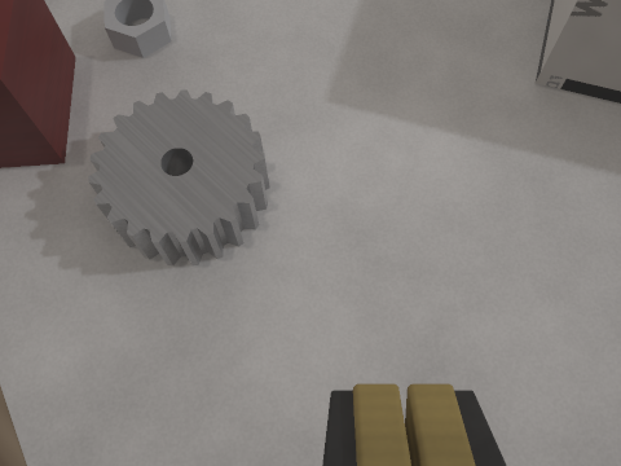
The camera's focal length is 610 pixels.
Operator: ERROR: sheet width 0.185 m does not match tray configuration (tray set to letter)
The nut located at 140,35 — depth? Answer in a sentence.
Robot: The depth is 0.163 m.
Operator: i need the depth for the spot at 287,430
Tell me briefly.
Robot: Close to 0.13 m.
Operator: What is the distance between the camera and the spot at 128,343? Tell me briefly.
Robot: Around 0.138 m.
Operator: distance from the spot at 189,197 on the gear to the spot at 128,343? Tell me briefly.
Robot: Straight line: 0.036 m.
